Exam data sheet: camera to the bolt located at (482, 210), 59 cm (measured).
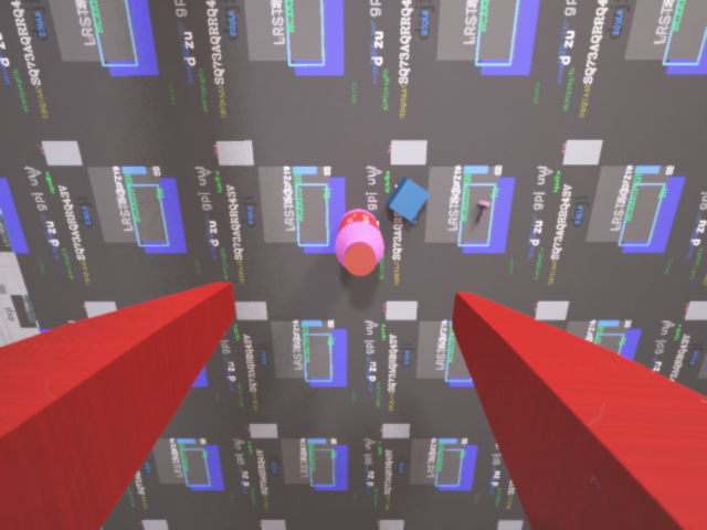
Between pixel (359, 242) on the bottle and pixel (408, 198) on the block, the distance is 15.3 cm.
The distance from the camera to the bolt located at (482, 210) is 59 cm.
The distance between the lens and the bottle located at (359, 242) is 43.8 cm.
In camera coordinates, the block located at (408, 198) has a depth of 54.5 cm.
